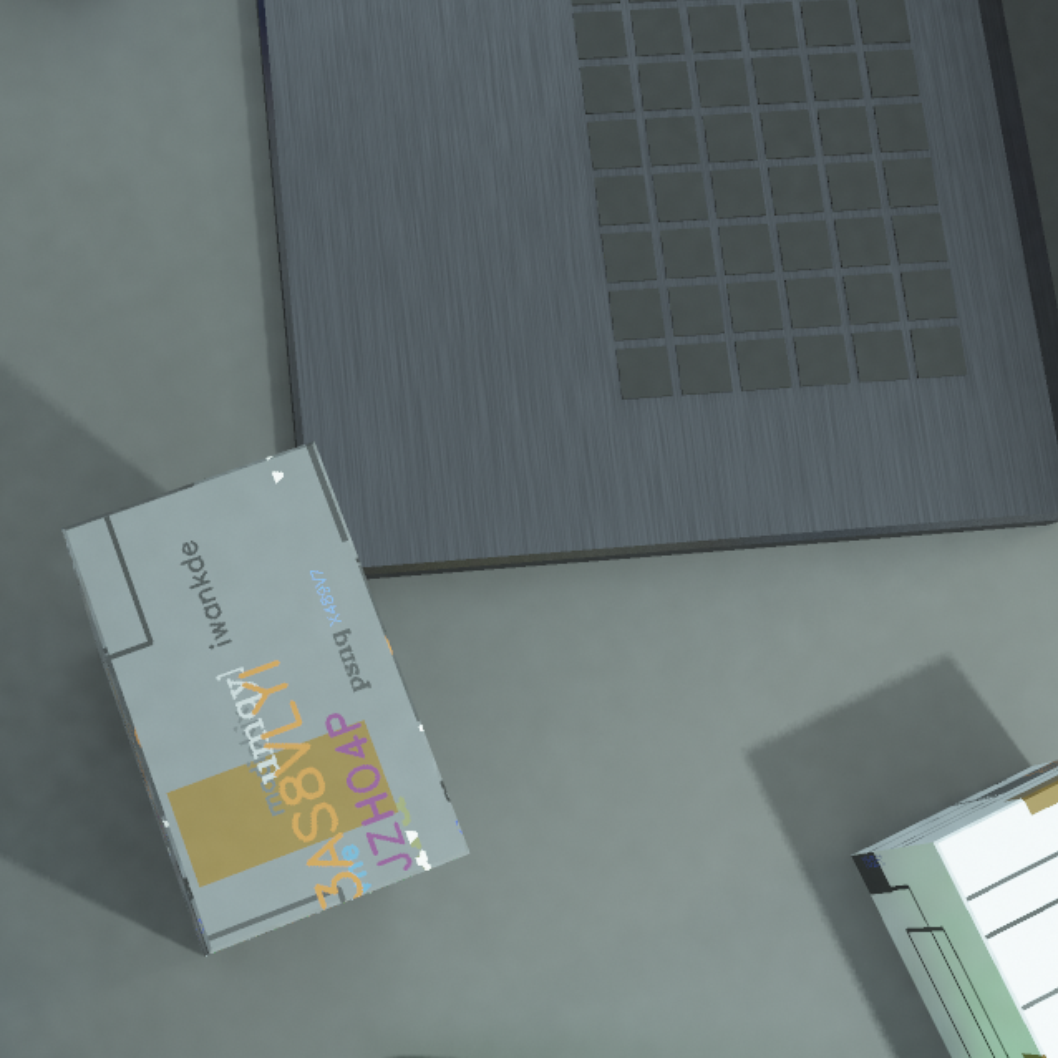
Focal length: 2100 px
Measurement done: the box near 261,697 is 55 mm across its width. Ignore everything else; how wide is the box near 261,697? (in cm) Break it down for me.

Real size ≈ 5.5 cm (as stated)
Answer: 5.5 cm
